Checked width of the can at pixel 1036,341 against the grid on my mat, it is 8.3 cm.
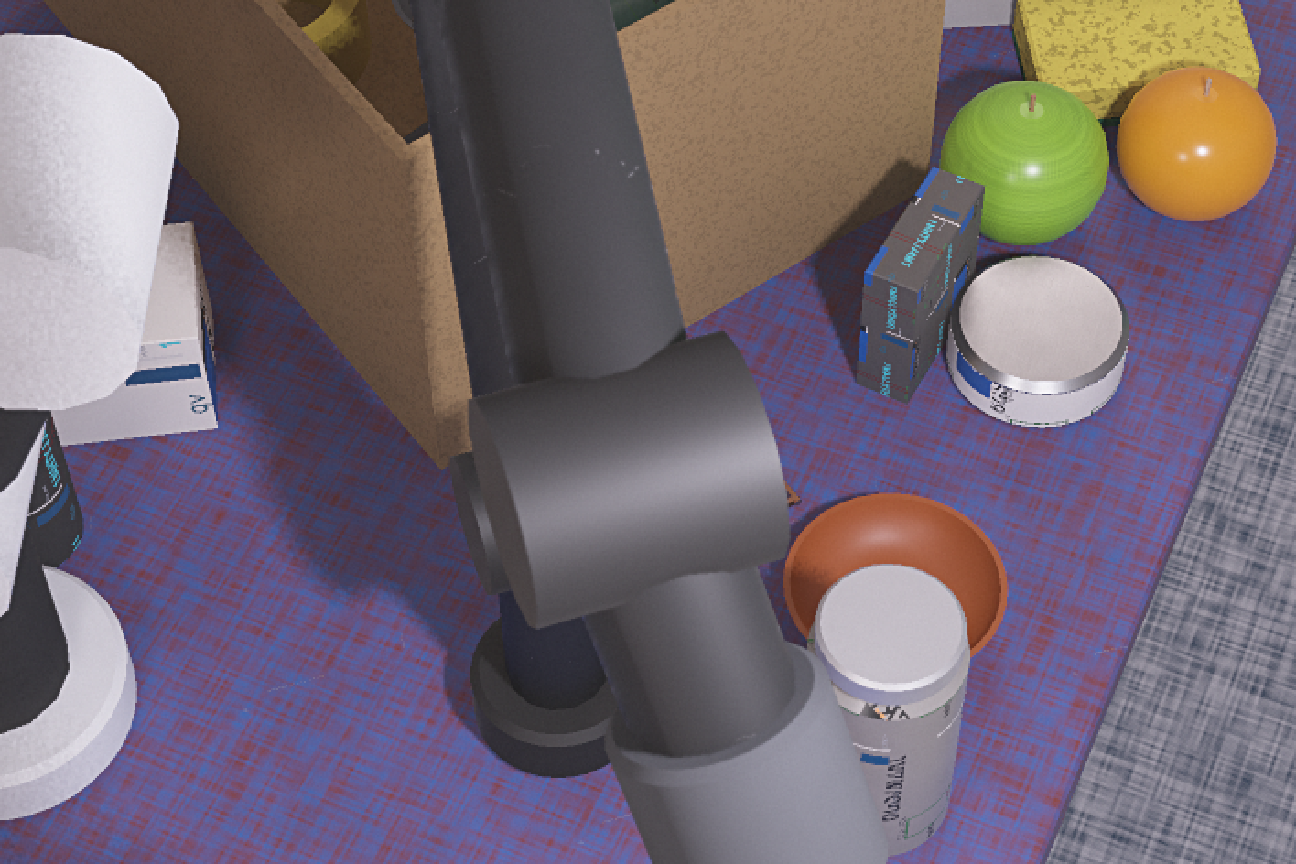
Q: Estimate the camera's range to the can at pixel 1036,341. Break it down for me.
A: Physical span = 8.3 cm (your figure)
Opposite edges: (950, 324), (1124, 359)
Apparent span = √((1124 − 950)² + (359 − 324)²) = 177 px
Focal length ≈ 2820 px
Distance = focal length × physical span ÷ apparent span = 2820 × 8.3 ÷ 177 = 132.2 cm
